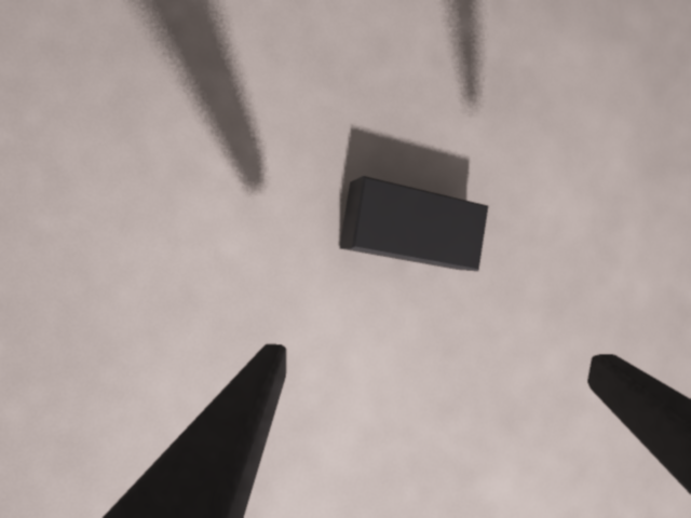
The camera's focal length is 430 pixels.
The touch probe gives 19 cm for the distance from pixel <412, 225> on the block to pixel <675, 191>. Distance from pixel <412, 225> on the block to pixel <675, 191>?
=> 19 cm
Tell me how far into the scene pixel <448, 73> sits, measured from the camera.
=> It's 22 cm away.
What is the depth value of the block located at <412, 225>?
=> Depth: 19 cm.
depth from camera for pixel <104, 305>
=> The camera is 17 cm from pixel <104, 305>.
